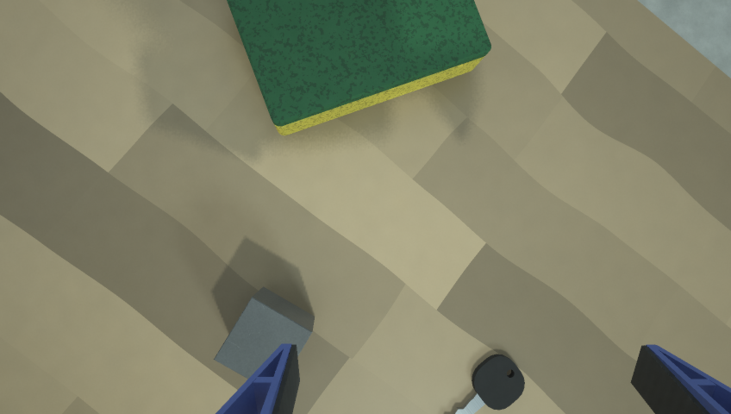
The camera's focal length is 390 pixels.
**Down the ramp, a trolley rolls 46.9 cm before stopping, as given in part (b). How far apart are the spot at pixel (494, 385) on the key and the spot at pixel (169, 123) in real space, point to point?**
20.3 cm

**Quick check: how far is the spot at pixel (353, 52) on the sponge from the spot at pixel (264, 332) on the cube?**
12.6 cm

